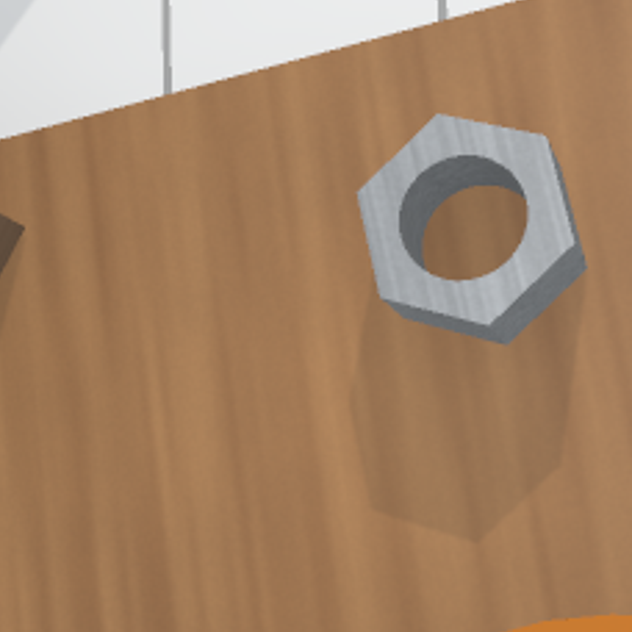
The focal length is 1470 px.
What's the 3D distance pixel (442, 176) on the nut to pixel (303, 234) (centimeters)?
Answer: 2.4 centimeters
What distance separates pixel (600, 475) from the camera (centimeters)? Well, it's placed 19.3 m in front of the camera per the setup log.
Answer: Roughly 19.3 centimeters. The 19.3 m figure must have the wrong number or unit.
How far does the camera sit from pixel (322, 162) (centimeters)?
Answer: 21.3 centimeters
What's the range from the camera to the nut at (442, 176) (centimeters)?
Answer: 19.9 centimeters
